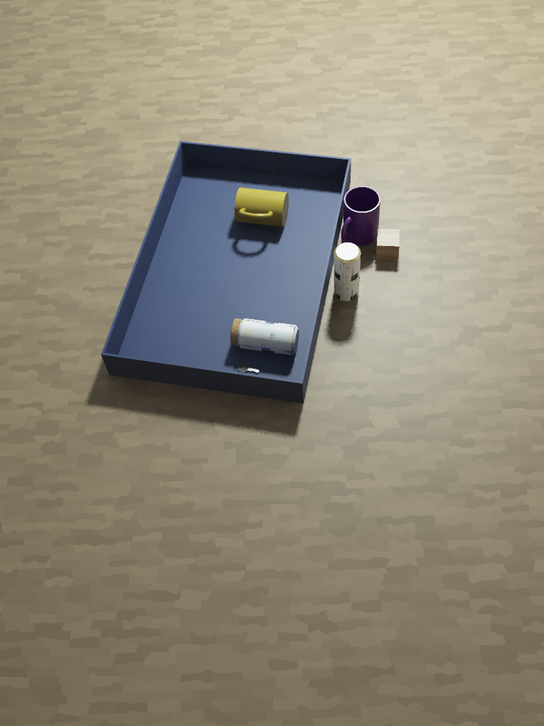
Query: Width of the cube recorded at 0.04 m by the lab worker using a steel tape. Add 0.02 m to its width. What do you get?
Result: That would be 0.06 m.
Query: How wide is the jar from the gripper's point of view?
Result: 0.05 m wide.
